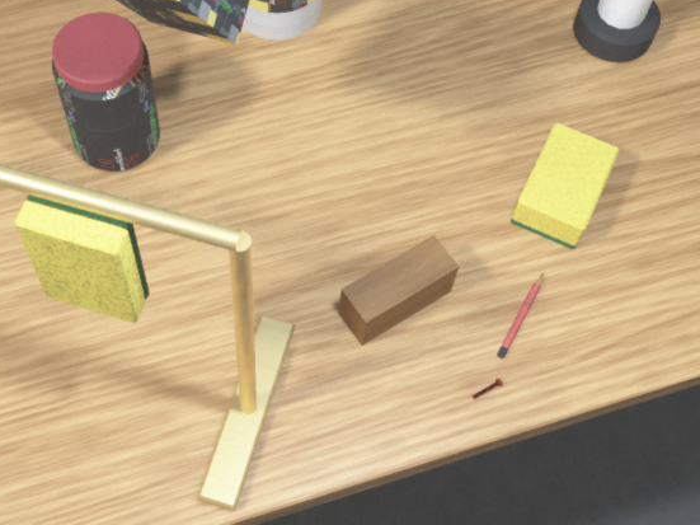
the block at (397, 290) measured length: 10 centimetres
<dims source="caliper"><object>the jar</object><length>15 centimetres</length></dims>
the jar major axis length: 15 centimetres
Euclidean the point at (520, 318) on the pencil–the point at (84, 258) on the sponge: 43 centimetres
